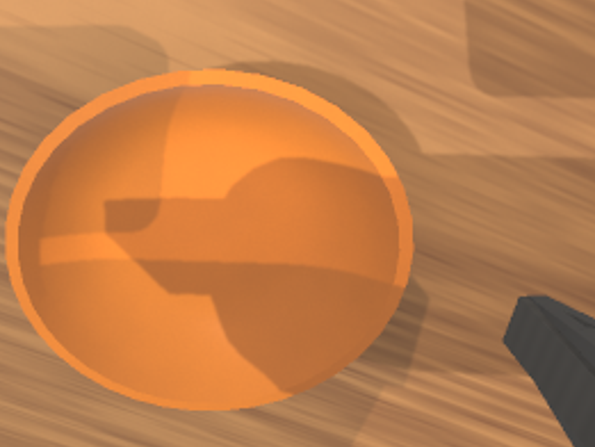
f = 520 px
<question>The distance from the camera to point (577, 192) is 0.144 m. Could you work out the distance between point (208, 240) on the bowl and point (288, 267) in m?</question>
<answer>0.021m</answer>
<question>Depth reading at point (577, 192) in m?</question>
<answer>0.144m</answer>
